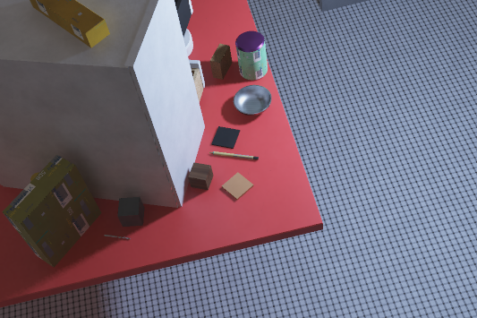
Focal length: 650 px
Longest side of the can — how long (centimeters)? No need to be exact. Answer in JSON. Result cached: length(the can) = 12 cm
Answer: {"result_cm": 12}
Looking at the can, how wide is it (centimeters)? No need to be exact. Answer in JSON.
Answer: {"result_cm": 7}
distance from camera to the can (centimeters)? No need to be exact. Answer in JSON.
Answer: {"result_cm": 158}
